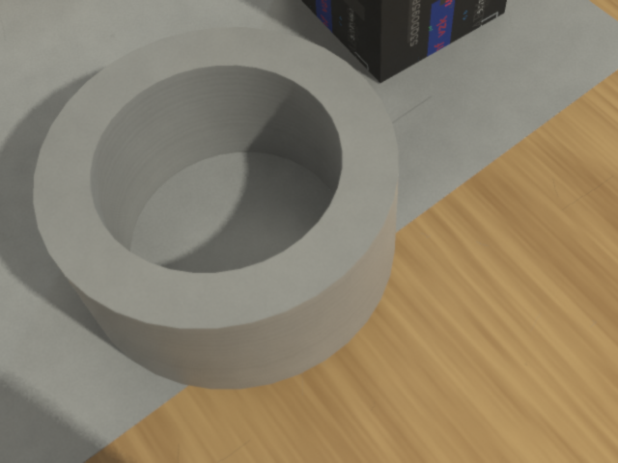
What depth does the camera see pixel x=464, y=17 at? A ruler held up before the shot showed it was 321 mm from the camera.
Measured from the camera, pixel x=464, y=17 is 321 mm away.
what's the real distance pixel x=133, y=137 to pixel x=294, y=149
Going straight from pixel x=133, y=137 to pixel x=294, y=149 covers 57 mm.
